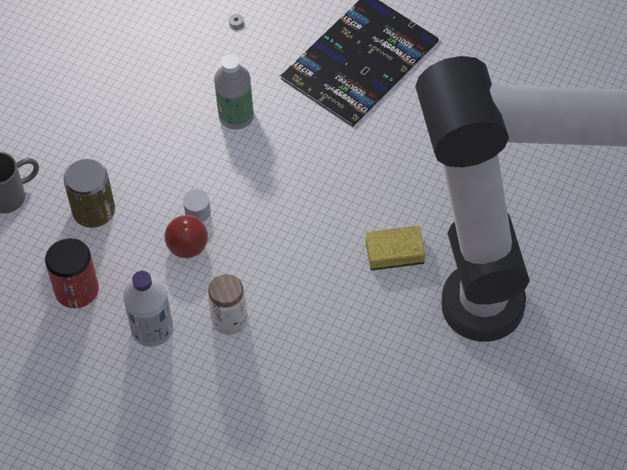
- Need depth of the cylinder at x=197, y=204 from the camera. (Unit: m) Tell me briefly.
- That's 3.03 m.
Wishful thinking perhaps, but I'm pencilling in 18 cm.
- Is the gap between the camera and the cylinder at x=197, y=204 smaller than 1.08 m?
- No.
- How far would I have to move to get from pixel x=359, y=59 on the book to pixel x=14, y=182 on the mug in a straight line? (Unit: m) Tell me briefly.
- They're about 0.66 m apart.
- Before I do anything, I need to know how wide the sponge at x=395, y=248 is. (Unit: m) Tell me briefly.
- Approximately 0.07 m.
